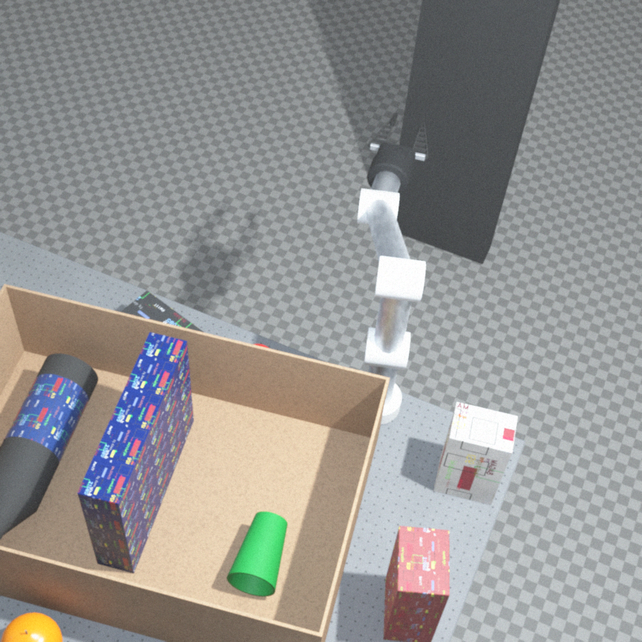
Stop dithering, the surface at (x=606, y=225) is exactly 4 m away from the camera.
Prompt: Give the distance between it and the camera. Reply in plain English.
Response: No need to estimate: it's 4 m.

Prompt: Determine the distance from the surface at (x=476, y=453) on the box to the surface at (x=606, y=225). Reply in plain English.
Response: I get 2.32 m.

